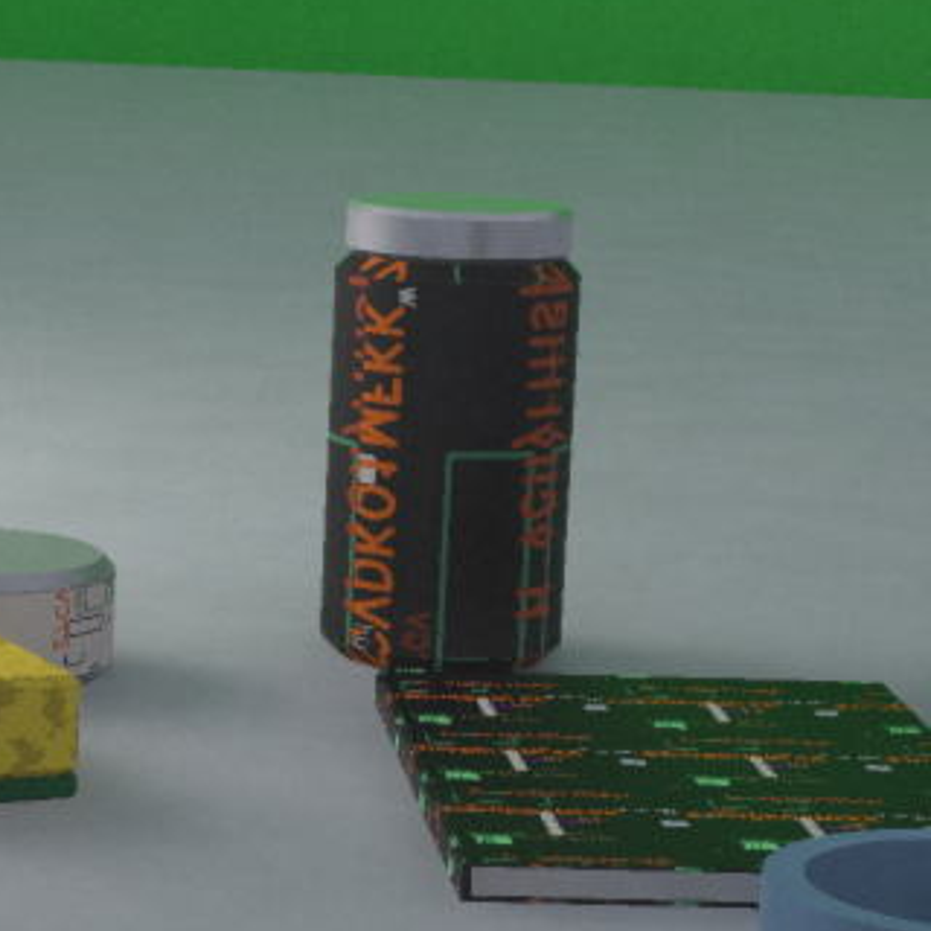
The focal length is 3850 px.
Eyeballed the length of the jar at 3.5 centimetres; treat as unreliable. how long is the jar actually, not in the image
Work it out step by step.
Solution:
Distance ≈ 111.8 cm
Edges: (437, 671), (462, 195)
Span in pixels = √((462 − 437)² + (671 − 195)²) = 477 px
Actual span = distance × span in pixels / focal length = 111.8 × 477 / 3850 = 13.9 cm
